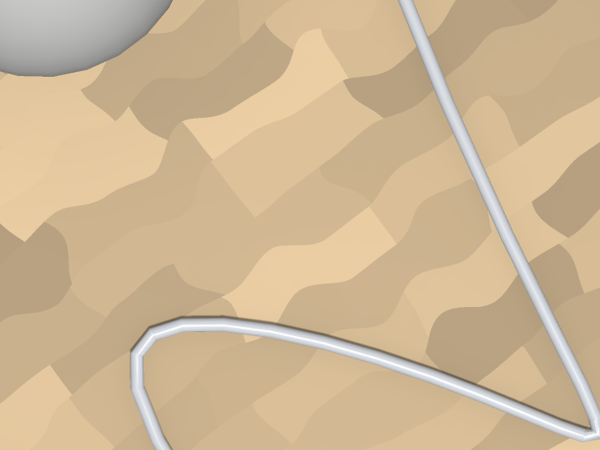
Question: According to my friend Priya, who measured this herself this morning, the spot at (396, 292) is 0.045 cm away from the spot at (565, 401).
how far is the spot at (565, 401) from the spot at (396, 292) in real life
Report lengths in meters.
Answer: It looks closer to 0.045 metres, so I'd double-check that 0.045 cm.

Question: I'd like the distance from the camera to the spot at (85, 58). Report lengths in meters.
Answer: 0.596 metres

